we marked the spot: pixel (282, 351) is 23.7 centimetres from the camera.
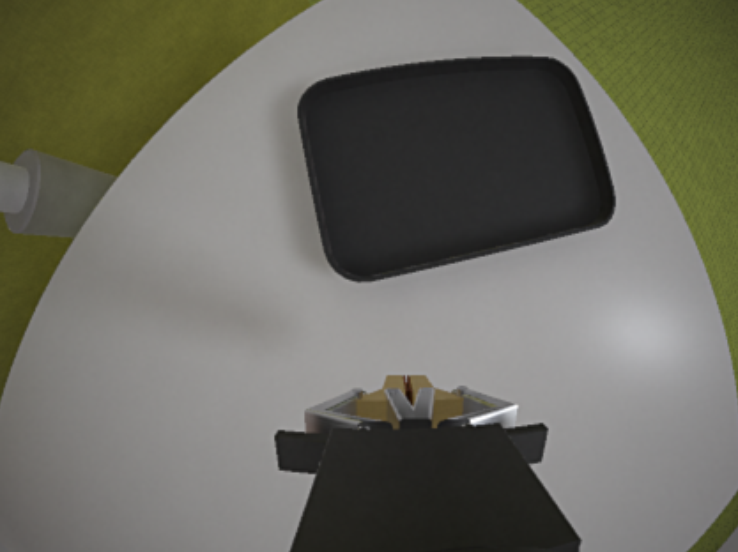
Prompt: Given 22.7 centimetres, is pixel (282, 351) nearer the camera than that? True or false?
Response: False

